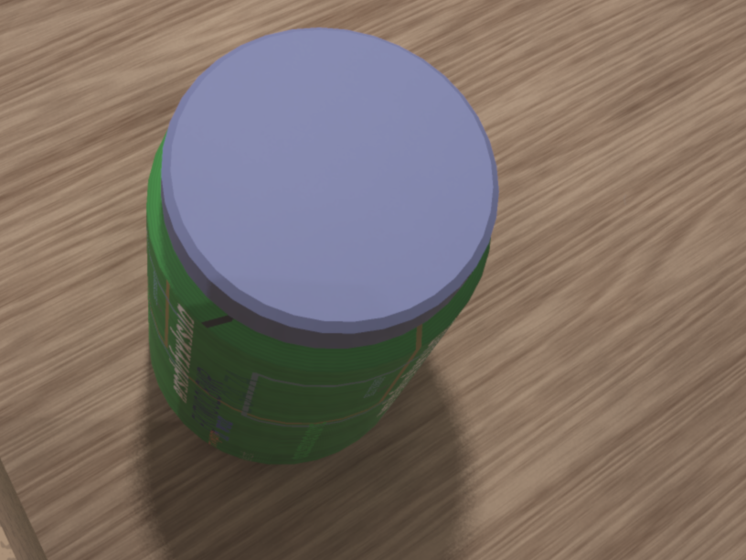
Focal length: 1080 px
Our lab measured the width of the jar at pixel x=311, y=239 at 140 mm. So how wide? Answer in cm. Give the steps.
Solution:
Real size: about 14.0 cm (given)
There's nothing to calculate: the width is 14.0 cm.
